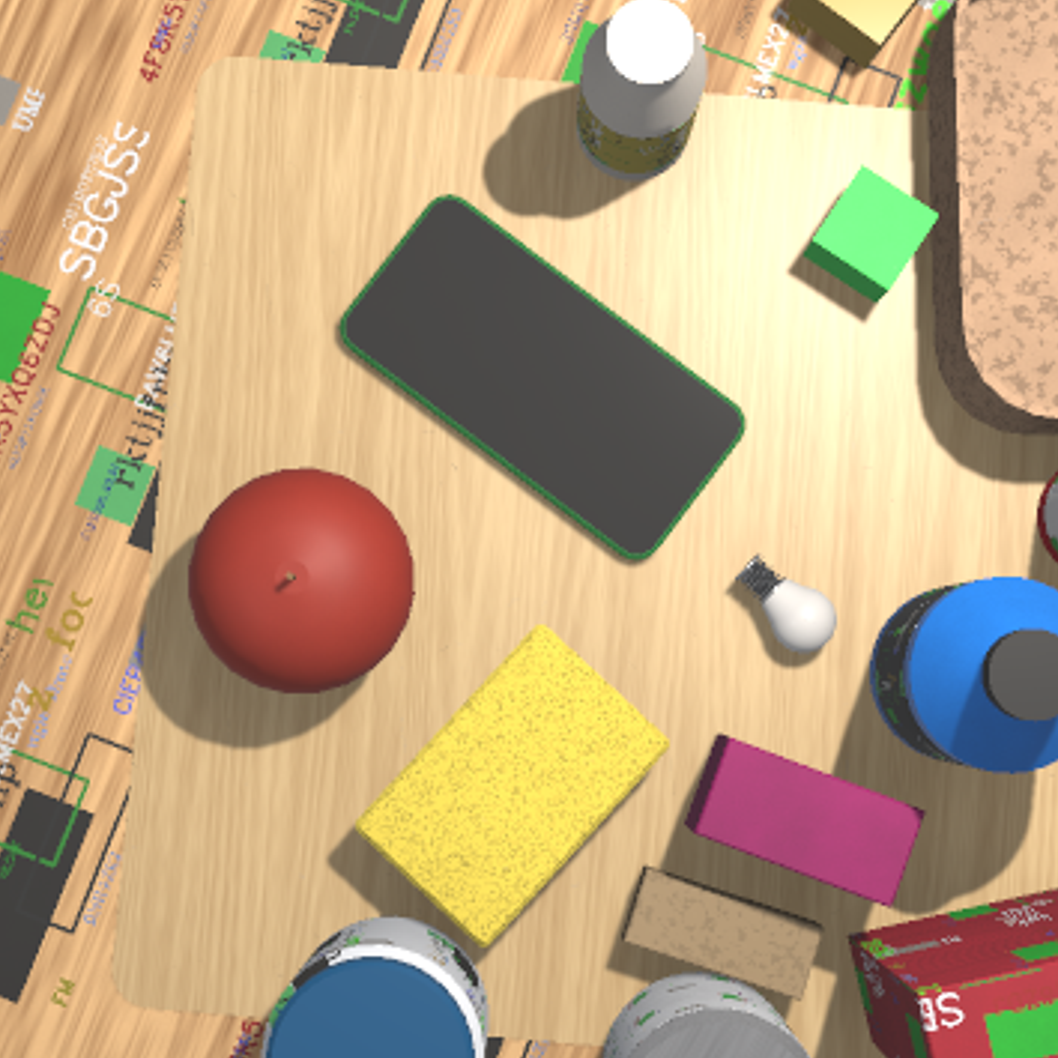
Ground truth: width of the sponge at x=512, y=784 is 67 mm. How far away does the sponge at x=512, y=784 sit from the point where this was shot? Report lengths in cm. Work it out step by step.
Actual size = 6.7 cm, as given
Endpoints: (445, 723), (579, 847)
Size in pixels = √((579 - 445)² + (847 - 723)²) = 183 px
Focal length ≈ 2460 px
Depth = focal length · actual size / size in pixels = 2460 · 6.7 / 183 = 90.1 cm
